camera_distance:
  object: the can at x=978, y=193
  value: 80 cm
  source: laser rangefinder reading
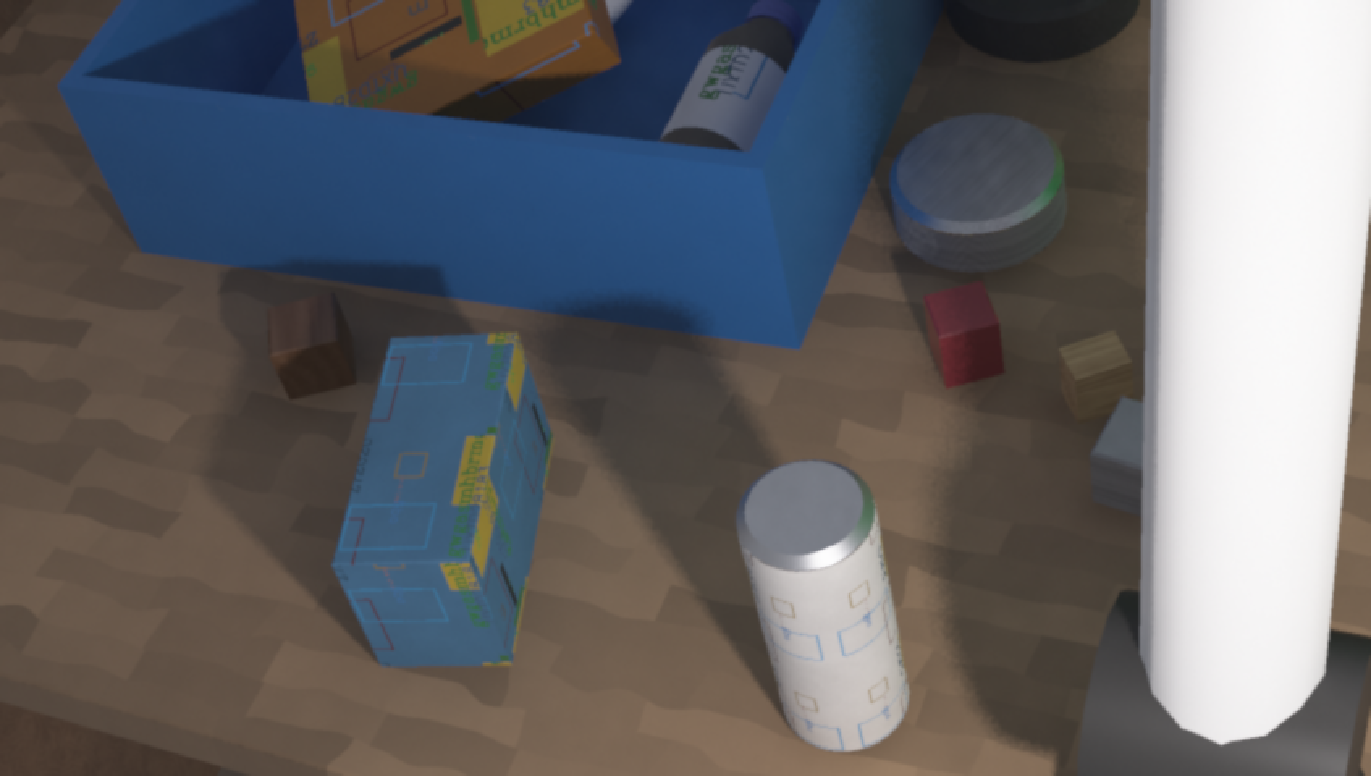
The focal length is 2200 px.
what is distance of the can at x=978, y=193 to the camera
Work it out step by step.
Distance ~ 80.0 cm, as given
Answer: 80.0 cm
